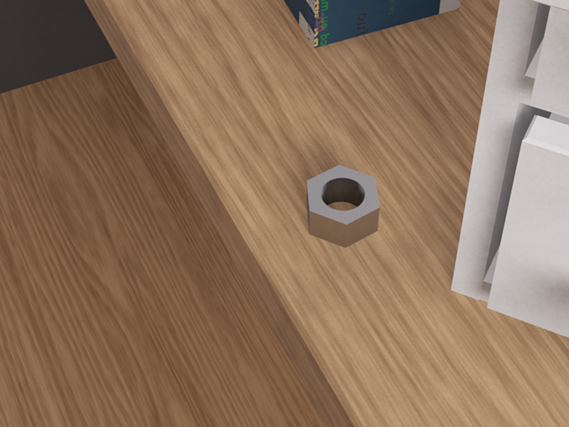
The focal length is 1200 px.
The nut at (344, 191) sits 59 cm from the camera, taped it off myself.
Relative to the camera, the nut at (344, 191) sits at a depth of 59 cm.
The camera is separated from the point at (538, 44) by 46 cm.
